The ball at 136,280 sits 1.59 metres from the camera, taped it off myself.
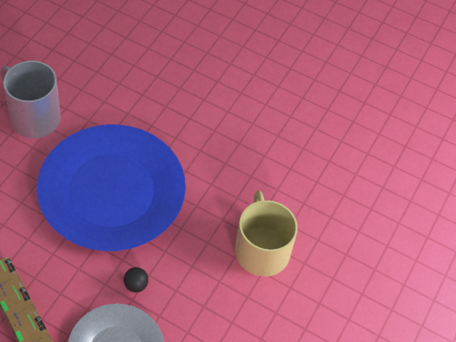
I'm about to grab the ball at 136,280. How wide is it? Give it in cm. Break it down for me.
Distance from the camera ≈ 159.0 cm (given)
Edge pixels: (123, 279), (147, 279)
Size in the image = 147 − 123 = 24 px
Focal length ≈ 920 px
Actual size = distance from the camera × size in the image ÷ focal length = 159.0 × 24 ÷ 920 = 4.1 cm
